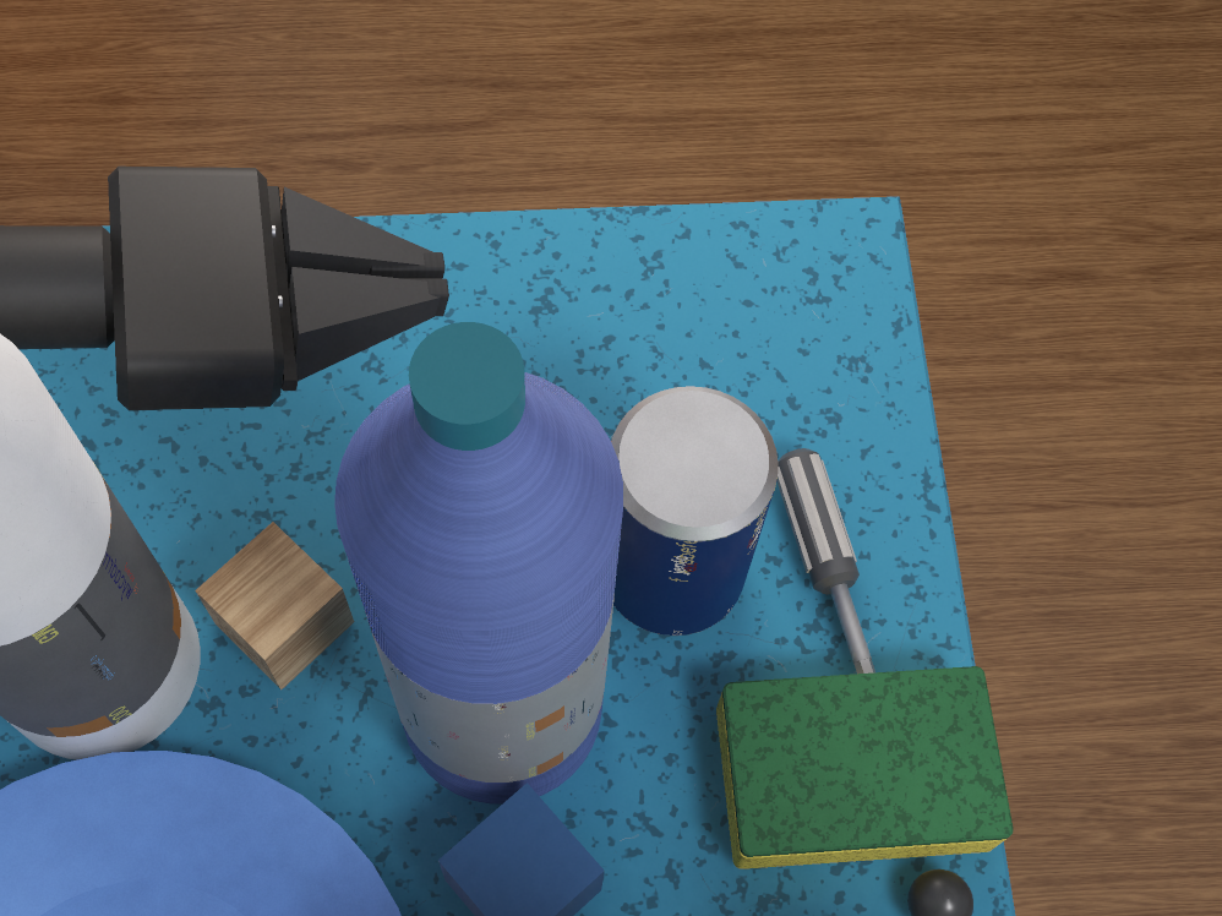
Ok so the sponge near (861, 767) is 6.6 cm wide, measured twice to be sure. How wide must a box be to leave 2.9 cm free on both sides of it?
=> It works out to 12.4 cm.
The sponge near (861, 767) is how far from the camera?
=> It's 56.4 cm away.
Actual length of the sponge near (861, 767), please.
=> 9.9 cm end to end.
